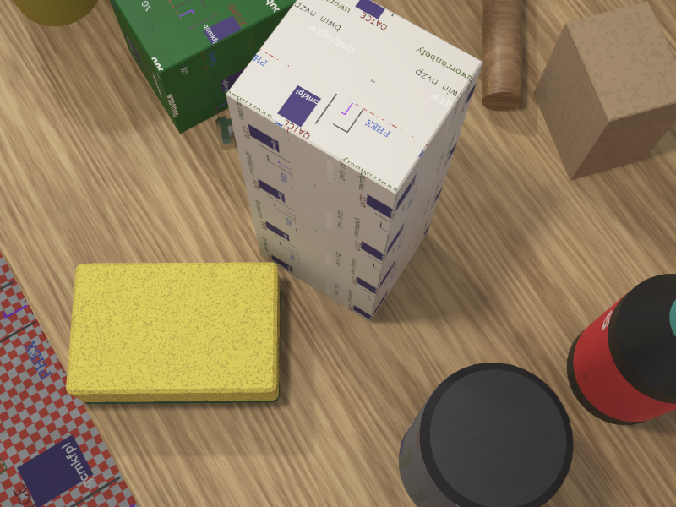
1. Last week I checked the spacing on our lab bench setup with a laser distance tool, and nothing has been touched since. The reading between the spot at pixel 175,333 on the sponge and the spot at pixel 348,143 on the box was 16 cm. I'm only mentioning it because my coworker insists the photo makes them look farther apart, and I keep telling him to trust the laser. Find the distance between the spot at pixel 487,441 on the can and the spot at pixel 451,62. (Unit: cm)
Approx. 13 cm
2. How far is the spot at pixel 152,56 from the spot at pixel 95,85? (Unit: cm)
Approx. 8 cm
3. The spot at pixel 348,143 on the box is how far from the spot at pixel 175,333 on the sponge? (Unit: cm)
16 cm
